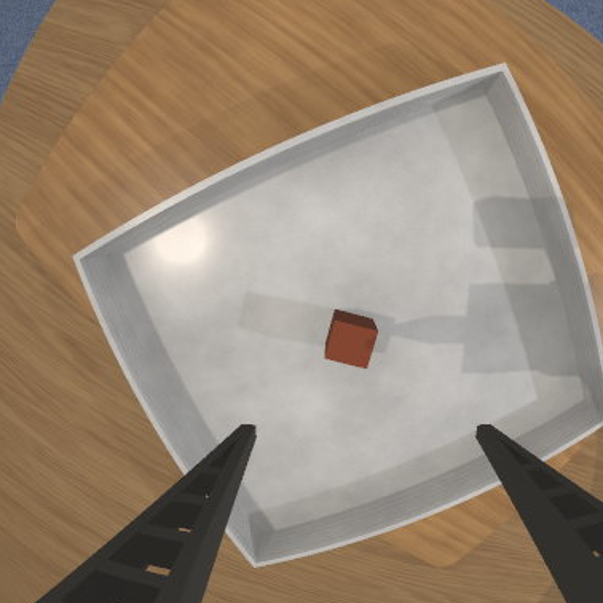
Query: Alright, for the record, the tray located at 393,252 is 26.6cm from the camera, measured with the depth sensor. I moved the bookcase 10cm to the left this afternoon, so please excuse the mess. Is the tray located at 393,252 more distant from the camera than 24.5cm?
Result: Yes.
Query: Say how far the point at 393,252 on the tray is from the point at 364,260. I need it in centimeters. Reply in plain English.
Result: It comes to 2.1cm.
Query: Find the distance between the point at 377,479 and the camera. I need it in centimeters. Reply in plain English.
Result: The camera is 30cm from the point at 377,479.
